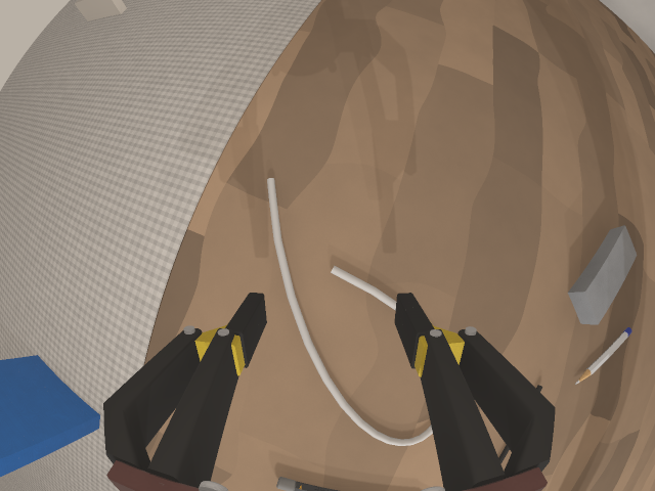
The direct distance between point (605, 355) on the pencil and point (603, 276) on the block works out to 7.7 cm.
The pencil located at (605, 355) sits 15 cm from the camera.
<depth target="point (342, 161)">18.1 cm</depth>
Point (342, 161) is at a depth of 18.1 cm.
